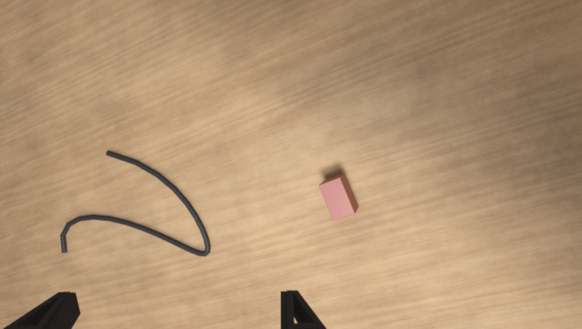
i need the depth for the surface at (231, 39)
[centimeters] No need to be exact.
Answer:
The depth is 45 centimetres.
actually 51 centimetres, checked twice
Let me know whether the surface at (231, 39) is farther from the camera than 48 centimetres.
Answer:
Yes.
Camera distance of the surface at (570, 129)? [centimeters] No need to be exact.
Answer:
The depth is 42 centimetres.
